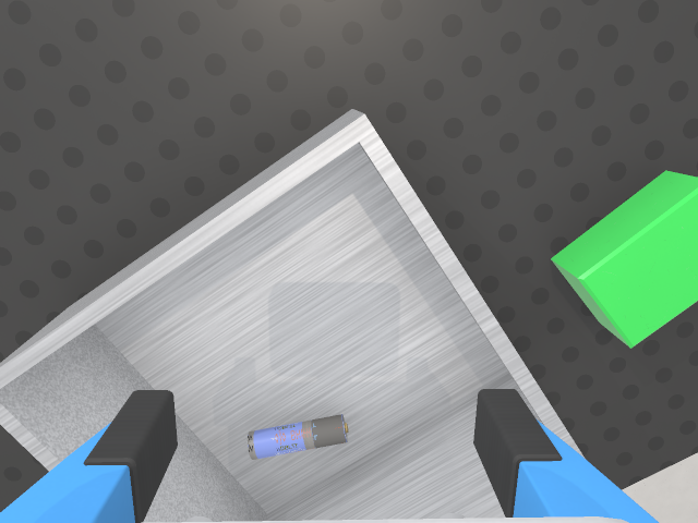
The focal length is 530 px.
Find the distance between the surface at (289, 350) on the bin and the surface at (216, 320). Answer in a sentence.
The vector from the surface at (289, 350) on the bin to the surface at (216, 320) has a length of 1.5 in.
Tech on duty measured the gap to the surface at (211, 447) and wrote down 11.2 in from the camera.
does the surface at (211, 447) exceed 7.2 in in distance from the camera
Yes
